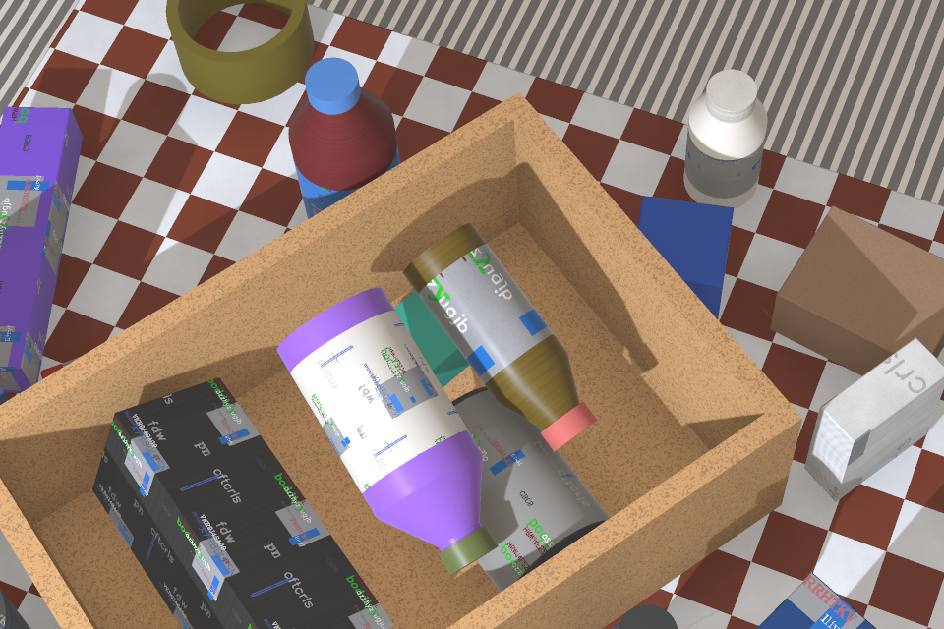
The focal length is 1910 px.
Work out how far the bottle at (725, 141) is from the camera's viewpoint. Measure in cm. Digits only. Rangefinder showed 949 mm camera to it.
94.9
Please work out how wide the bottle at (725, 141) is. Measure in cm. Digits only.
3.8
